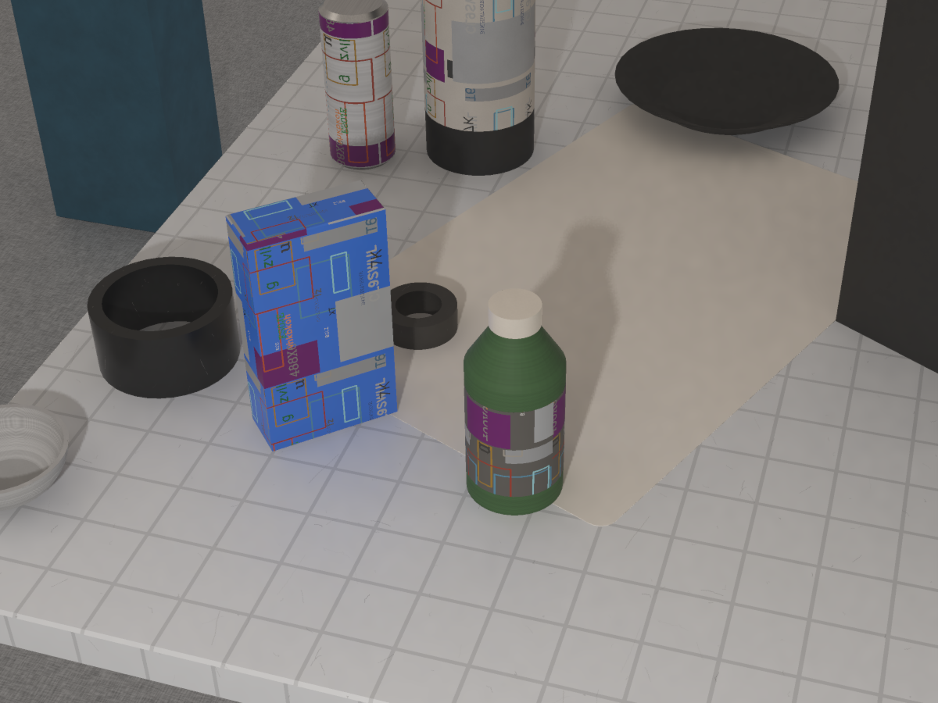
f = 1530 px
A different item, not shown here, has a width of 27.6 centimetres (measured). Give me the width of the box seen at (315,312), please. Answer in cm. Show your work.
Depth ≈ 92.5 cm
Edge pixels: (240, 326), (391, 305)
Apparent size = √((391 - 240)² + (326 - 305)²) = 152 px
Physical size = depth × apparent size / focal length = 92.5 × 152 / 1530 = 9.2 cm
